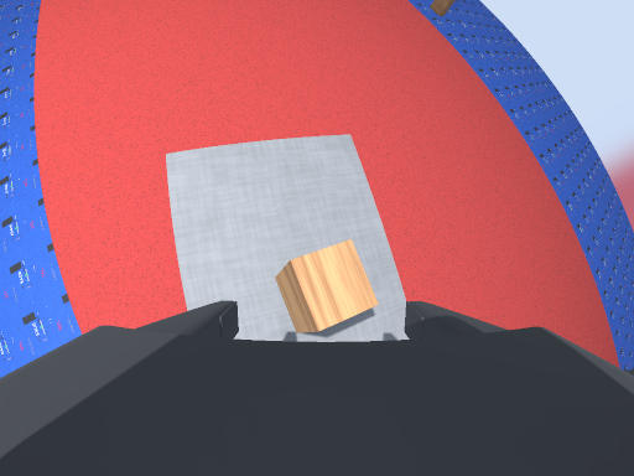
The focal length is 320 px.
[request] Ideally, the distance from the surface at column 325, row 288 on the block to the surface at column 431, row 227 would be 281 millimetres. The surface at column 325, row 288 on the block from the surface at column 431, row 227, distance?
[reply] About 225 millimetres.
